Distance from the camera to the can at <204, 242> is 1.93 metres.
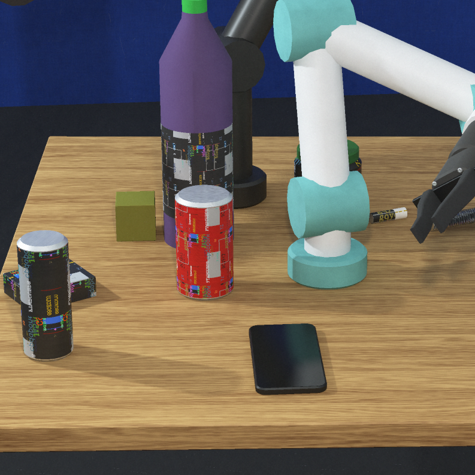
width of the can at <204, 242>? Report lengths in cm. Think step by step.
Depth = 193.0 cm (as stated)
Opposite edges: (176, 243), (232, 242)
Size in pixels = sqrt((232 - 176)^2 + (243 - 242)^2) = 56 px
Focal length: about 1680 px
Physical size = depth * size in pixels / focal length = 193.0 * 56 / 1680 = 6.4 cm
